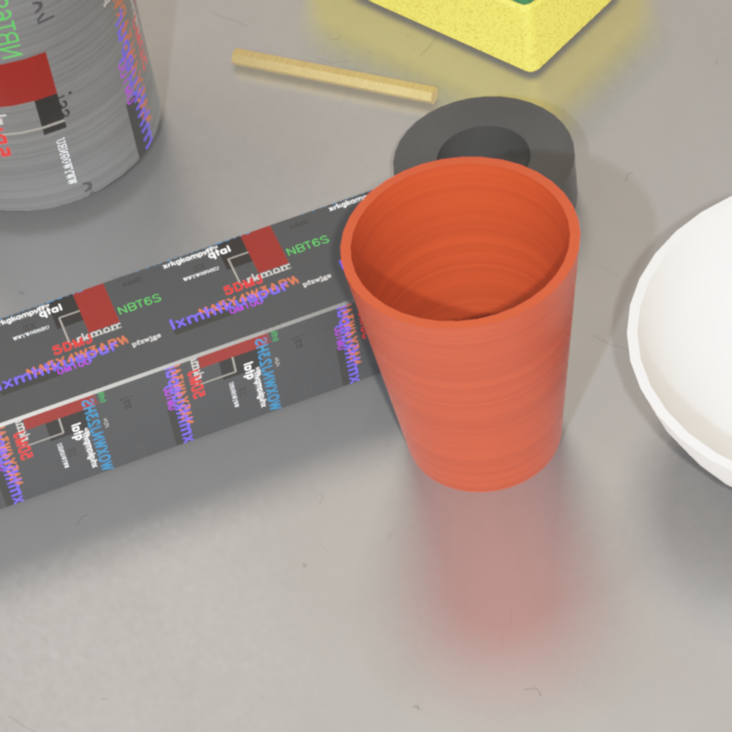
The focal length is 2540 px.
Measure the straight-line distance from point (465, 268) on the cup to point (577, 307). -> About 0.063 m.
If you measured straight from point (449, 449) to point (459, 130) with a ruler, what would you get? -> About 0.146 m.
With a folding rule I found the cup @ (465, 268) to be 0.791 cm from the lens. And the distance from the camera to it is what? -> It looks closer to 0.791 m, so I'd double-check that 0.791 cm.
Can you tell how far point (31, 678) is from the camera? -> About 0.764 m.
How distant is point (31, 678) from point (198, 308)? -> About 0.129 m.
